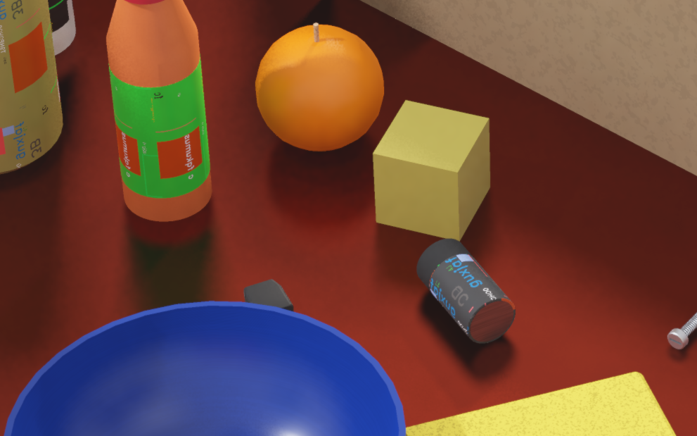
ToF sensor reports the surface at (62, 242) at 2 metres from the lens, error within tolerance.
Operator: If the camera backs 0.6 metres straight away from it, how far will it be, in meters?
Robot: 2.6 metres
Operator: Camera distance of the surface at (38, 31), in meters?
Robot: 2 metres
